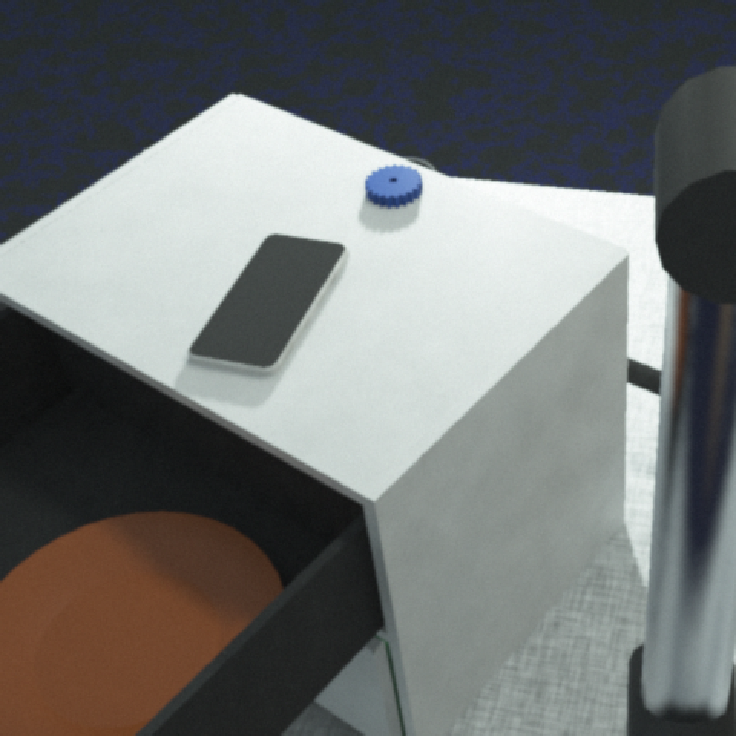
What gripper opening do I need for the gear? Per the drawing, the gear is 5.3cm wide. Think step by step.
True span = 5.3 cm (your figure)
Answer: 5.3 cm
